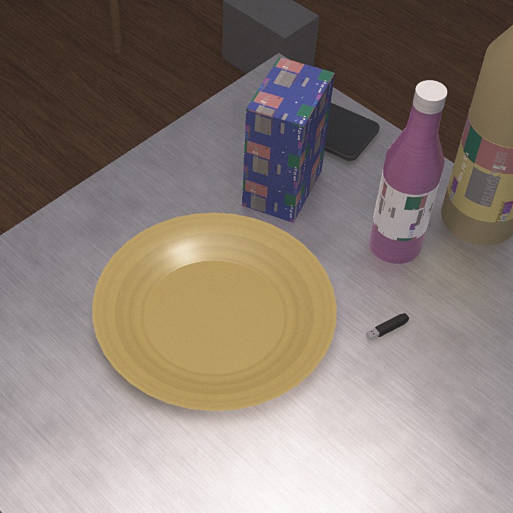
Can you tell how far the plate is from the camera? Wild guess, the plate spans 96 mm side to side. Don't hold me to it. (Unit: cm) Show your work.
Actual size ≈ 26.0 cm
Edge pixels: (92, 311), (336, 311)
Apparent size = 336 − 92 = 244 px
Focal length ≈ 960 px
Distance from the camera = focal length × actual size / apparent size = 960 × 26.0 / 244 = 102.3 cm
